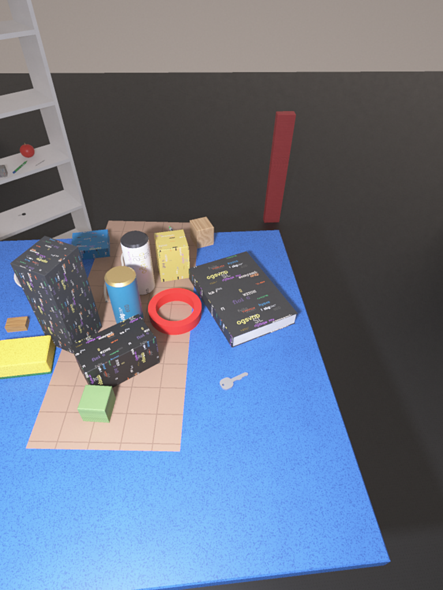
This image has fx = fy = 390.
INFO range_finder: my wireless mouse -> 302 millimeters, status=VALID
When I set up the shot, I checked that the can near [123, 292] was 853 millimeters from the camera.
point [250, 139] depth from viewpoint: 4287 millimeters.
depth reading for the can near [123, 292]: 853 millimeters.
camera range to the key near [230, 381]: 868 millimeters.
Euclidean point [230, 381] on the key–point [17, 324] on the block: 540 millimeters.
